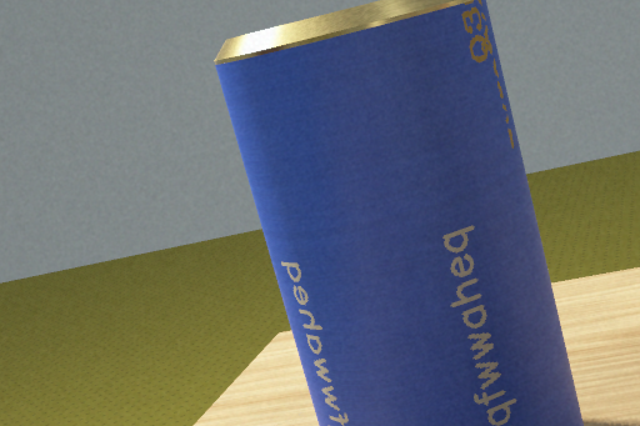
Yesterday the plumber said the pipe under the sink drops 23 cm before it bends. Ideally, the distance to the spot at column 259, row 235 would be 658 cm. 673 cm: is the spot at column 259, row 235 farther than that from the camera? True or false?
false
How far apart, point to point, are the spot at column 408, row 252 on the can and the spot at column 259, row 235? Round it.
480 cm
